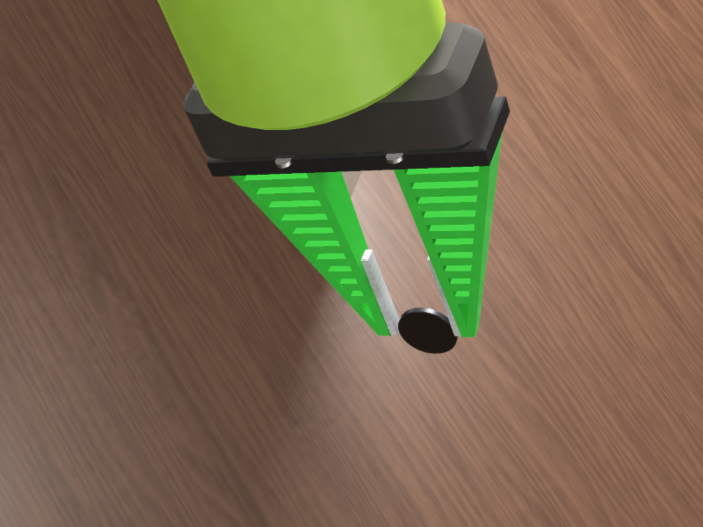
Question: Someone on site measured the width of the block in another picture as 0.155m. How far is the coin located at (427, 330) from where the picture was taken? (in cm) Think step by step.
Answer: Physical size ≈ 1.9 cm
Endpoints: (399, 320), (456, 340)
Size in pixels = √((456 − 399)² + (340 − 320)²) = 60 px
Focal length ≈ 1380 px
Depth = focal length × physical size / size in pixels = 1380 × 1.9 / 60 = 43.7 cm
